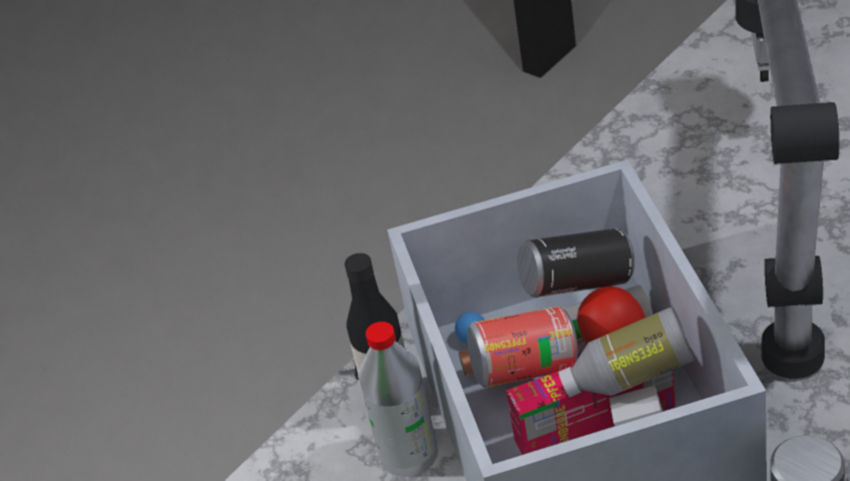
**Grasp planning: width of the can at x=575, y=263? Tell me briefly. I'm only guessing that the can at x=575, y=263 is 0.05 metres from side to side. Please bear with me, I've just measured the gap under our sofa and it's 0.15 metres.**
About 0.06 metres across.

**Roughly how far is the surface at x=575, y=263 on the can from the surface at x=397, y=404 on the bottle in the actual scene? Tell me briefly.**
About 0.26 metres apart.

